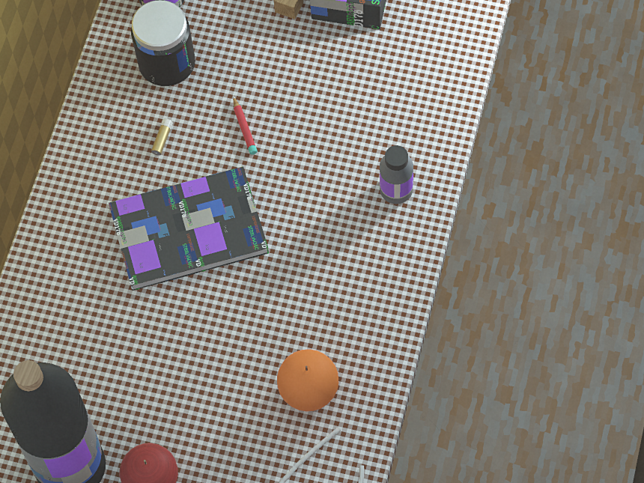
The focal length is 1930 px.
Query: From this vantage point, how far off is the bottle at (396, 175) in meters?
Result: 2.47 m
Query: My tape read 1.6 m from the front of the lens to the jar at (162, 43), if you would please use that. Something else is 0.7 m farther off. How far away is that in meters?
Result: 2.3 m
